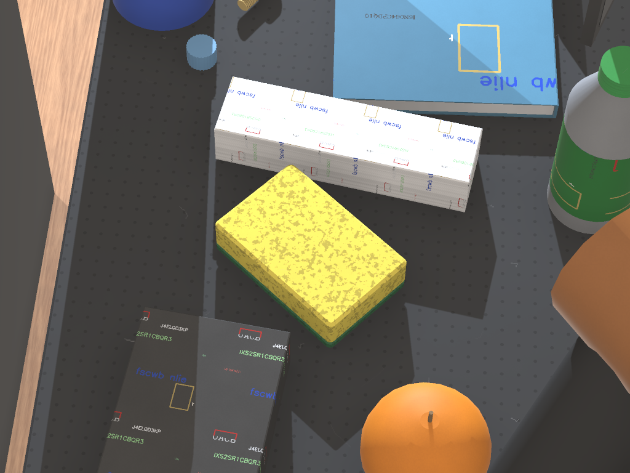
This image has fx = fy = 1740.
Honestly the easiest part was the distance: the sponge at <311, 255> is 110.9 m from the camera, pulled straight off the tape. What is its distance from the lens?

110.9 m can't be right. It looks like about 110.9 cm.

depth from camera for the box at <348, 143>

115 cm.

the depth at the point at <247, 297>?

112.6 cm.

